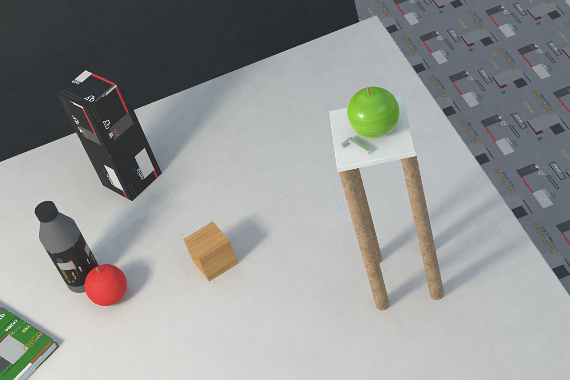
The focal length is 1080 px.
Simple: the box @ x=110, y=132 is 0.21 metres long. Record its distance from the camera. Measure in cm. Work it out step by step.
Real span ≈ 21.0 cm (your figure)
Edge pixels: (81, 73), (141, 191)
Span in the image = √((141 - 81)² + (191 - 73)²) = 132 px
Depth = focal length × real span / span in the image = 1080 × 21.0 / 132 = 171.8 cm
